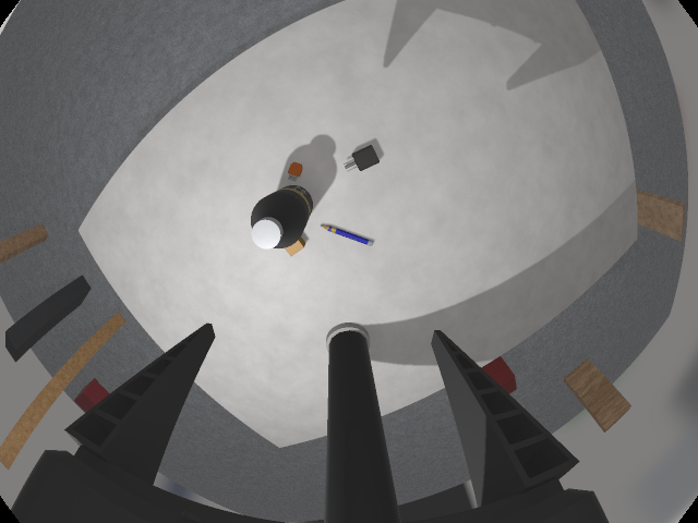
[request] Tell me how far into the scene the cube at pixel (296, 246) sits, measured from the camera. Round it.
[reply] 0.42 m
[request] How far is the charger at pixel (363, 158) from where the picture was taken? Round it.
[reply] 0.38 m
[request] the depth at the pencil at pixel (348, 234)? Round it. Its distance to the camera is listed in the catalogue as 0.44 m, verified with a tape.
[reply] 0.44 m
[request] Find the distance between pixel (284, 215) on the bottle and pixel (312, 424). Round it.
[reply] 0.63 m
